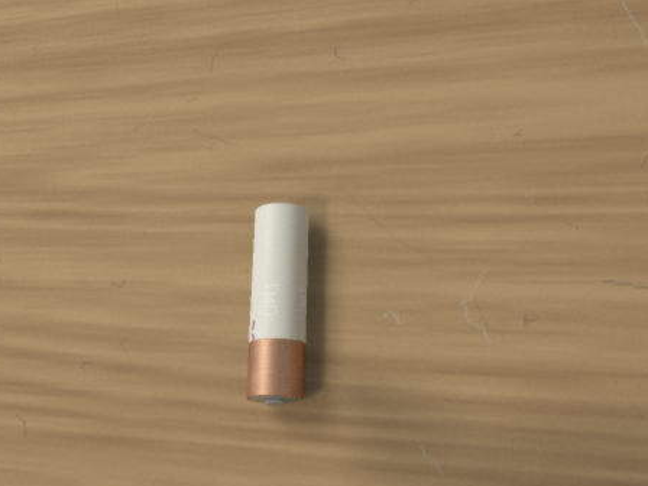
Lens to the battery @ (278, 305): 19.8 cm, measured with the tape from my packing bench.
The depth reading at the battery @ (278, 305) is 19.8 cm.
